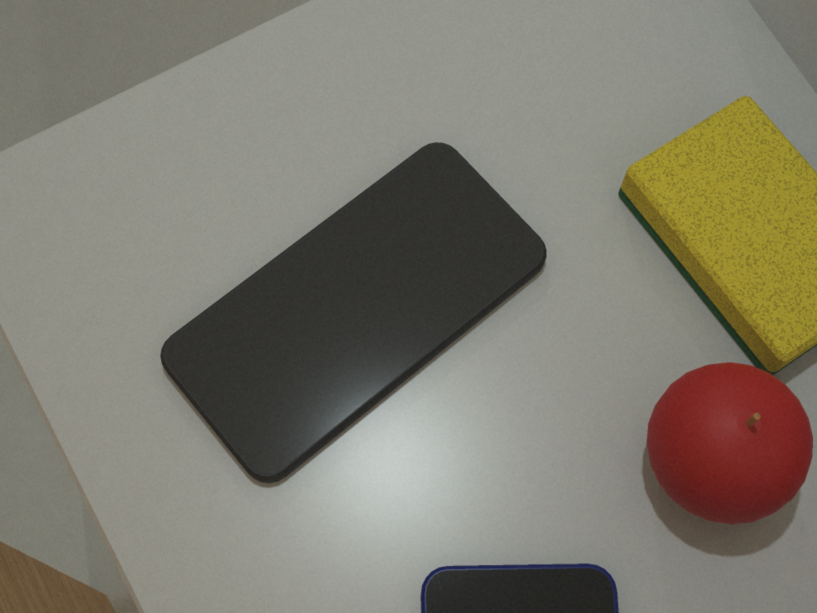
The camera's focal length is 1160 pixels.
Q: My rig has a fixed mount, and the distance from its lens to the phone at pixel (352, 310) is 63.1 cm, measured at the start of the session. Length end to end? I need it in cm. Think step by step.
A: Depth ≈ 63.1 cm (your figure)
Opposite edges: (208, 422), (495, 190)
Apparent size = √((495 - 208)² + (422 - 190)²) = 369 px
True size = depth × apparent size / focal length = 63.1 × 369 / 1160 = 20.1 cm
